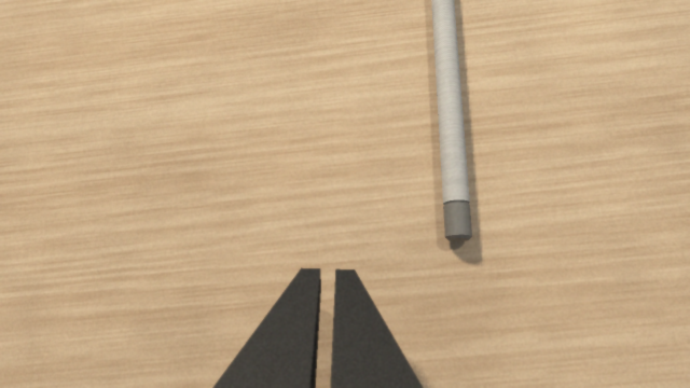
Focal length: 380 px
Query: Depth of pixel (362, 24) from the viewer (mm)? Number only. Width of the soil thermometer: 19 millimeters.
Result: 162
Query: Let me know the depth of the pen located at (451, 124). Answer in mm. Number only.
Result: 137
